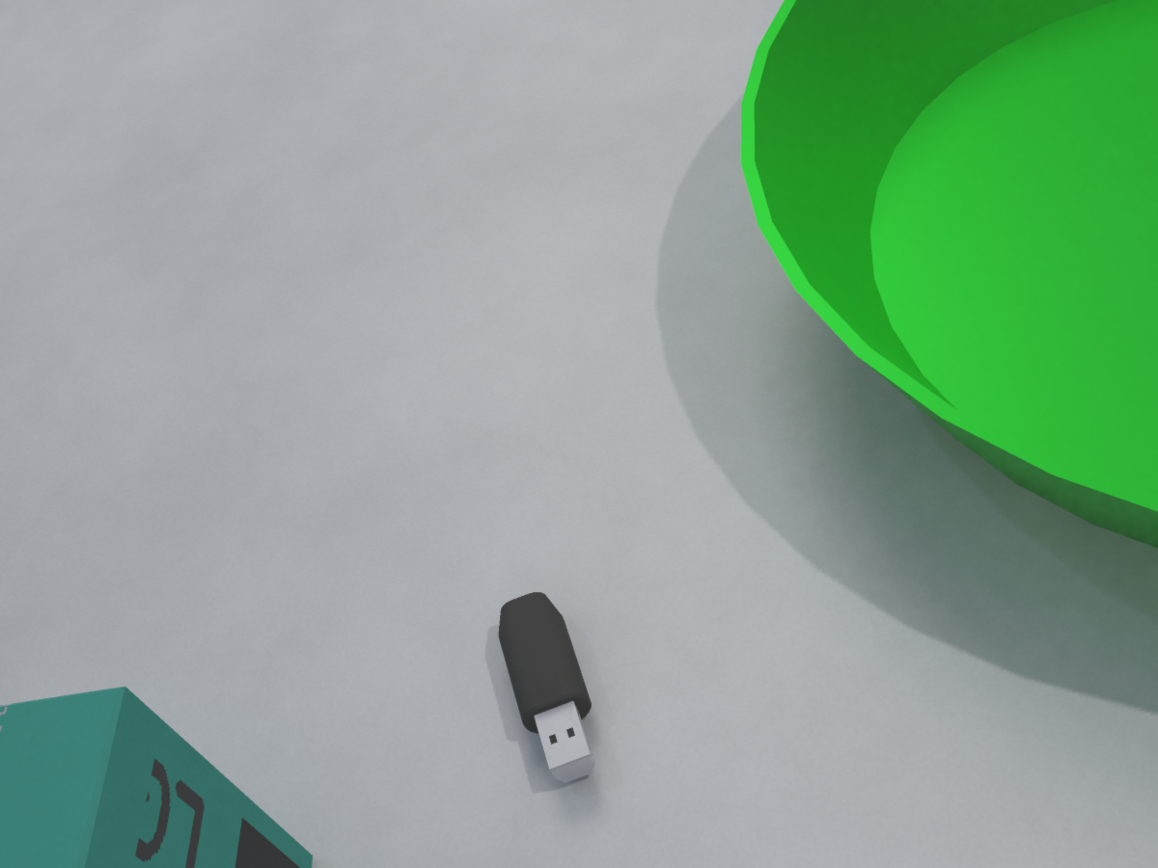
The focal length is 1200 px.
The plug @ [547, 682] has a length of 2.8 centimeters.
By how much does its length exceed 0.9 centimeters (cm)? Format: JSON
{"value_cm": 1.9}

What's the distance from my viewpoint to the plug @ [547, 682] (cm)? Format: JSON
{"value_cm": 16.7}

